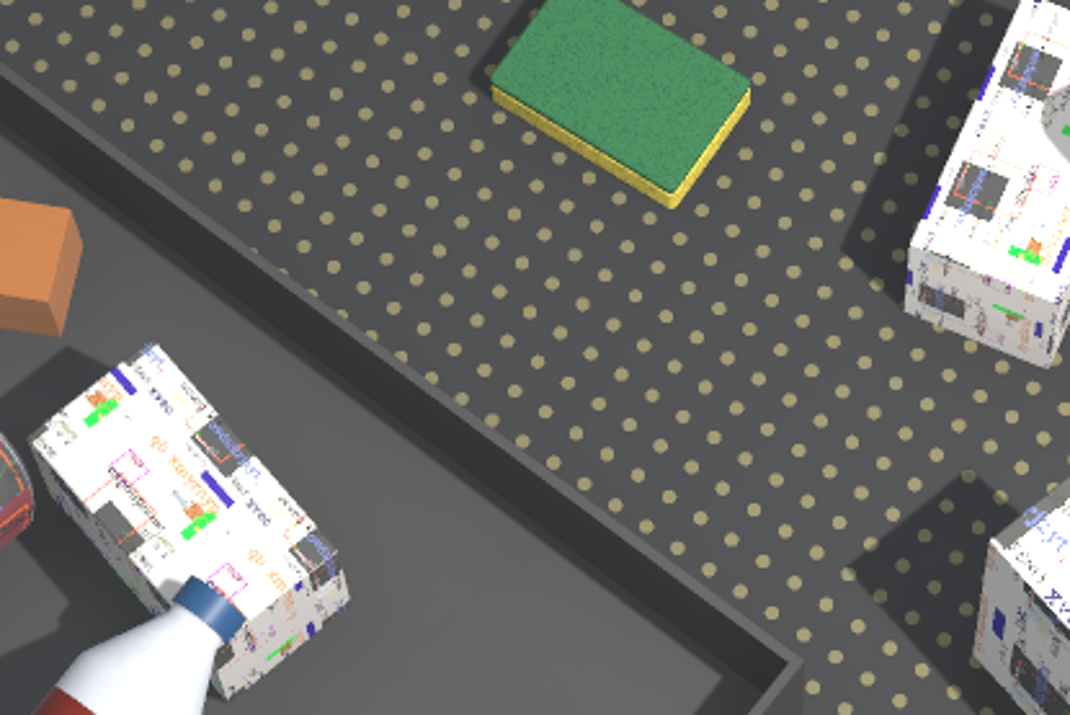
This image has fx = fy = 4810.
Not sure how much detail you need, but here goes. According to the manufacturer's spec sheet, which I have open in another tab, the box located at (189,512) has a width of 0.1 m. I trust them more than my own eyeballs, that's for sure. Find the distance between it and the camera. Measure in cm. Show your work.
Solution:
True size ≈ 10.0 cm (your figure)
Opposite edges: (121, 578), (258, 460)
Size in pixels = √((258 − 121)² + (578 − 460)²) = 181 px
Distance from the camera = focal length × true size / size in pixels = 4810 × 10.0 / 181 = 265.7 cm
